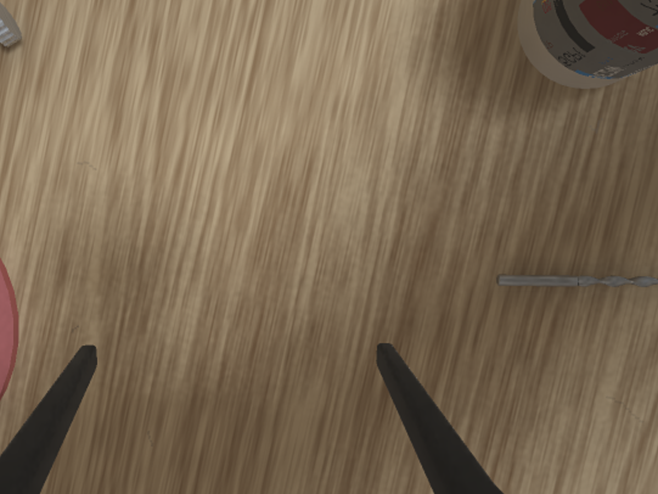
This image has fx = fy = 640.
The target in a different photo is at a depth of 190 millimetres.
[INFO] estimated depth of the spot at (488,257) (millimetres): 210
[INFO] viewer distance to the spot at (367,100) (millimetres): 207
